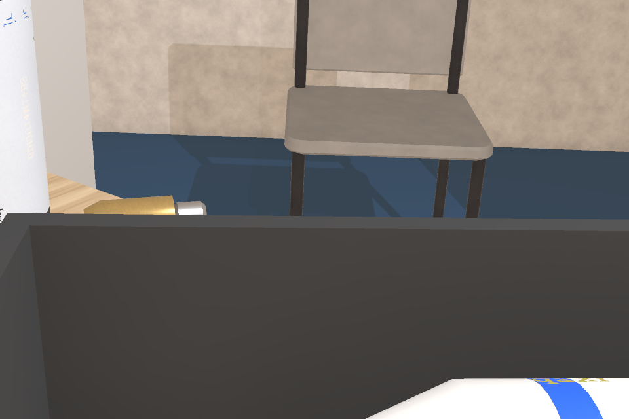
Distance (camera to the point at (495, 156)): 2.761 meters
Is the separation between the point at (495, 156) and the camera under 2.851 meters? Yes
